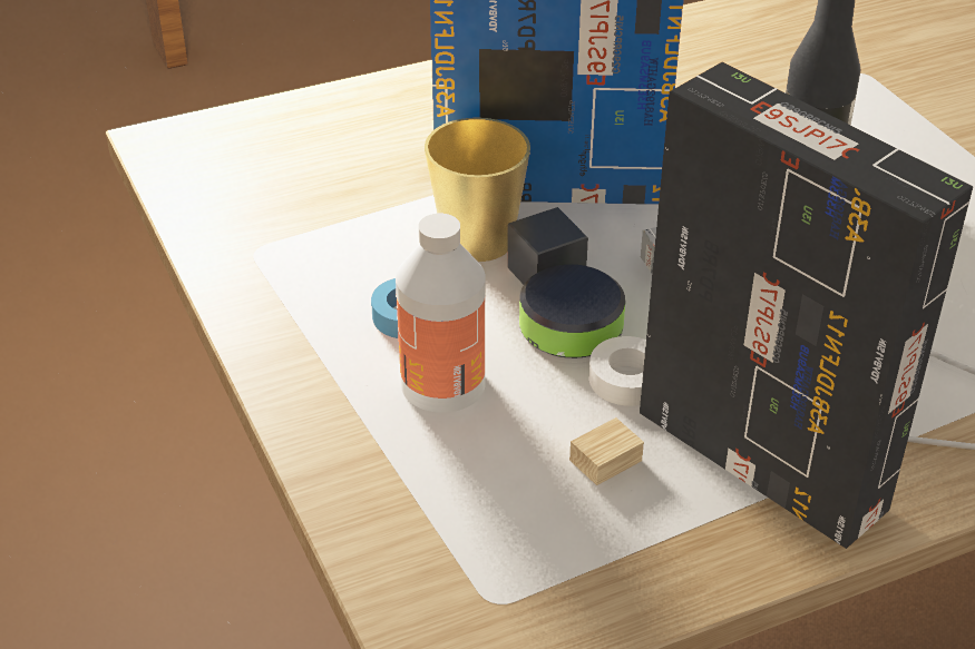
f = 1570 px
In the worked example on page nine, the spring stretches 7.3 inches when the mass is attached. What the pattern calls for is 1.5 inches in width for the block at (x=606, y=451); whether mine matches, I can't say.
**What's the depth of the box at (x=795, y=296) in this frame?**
It's about 40.4 inches away.

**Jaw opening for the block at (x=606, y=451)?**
My estimate is 2 inches.

